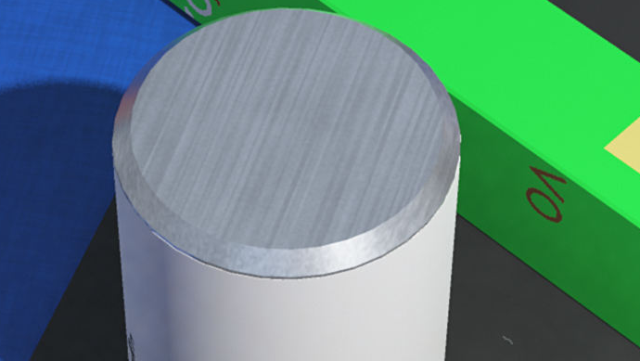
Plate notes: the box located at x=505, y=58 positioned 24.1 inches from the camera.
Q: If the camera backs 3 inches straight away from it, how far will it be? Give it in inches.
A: 27.1
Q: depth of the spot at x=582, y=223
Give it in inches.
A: 23.6
